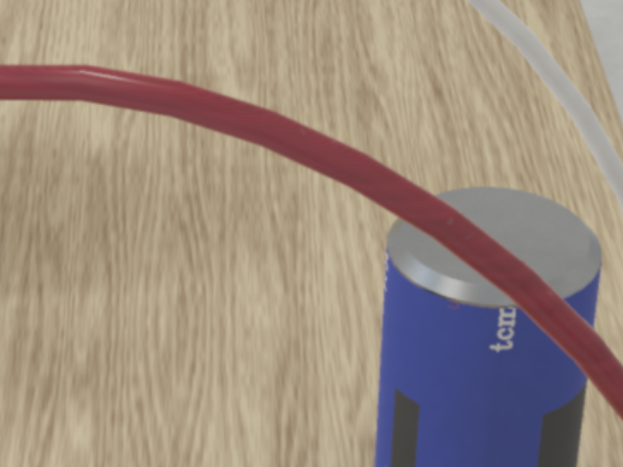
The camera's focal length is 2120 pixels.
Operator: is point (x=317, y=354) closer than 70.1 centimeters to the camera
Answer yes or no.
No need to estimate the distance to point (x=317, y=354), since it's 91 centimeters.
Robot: no
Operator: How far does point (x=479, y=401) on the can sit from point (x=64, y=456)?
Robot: Straight line: 19.7 centimeters.
